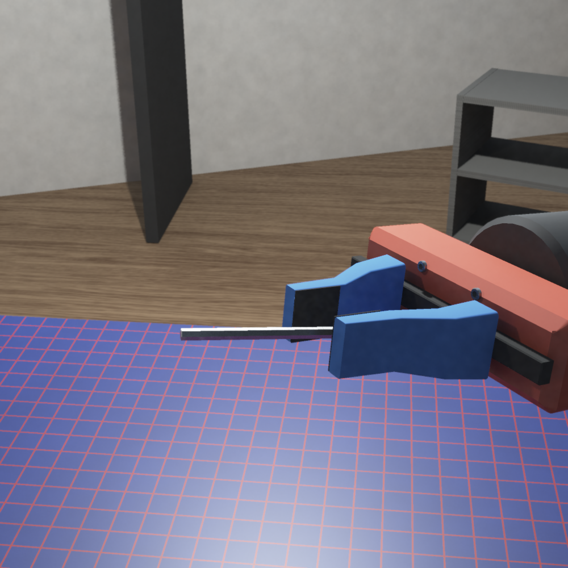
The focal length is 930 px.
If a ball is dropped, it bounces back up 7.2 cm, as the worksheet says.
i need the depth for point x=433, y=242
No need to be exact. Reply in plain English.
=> Point x=433, y=242 sits 41 cm from the camera.
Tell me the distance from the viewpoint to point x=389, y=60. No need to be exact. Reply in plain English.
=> The camera is separated from point x=389, y=60 by 328 cm.
